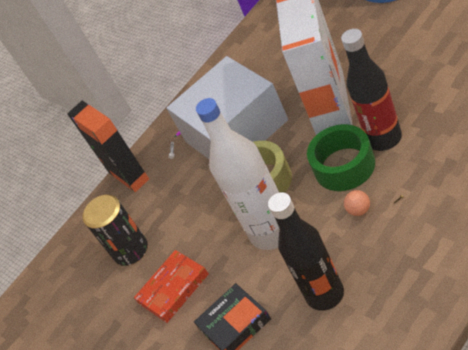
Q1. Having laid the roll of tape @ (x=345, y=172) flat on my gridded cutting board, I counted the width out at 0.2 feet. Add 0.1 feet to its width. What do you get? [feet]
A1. 0.3 feet

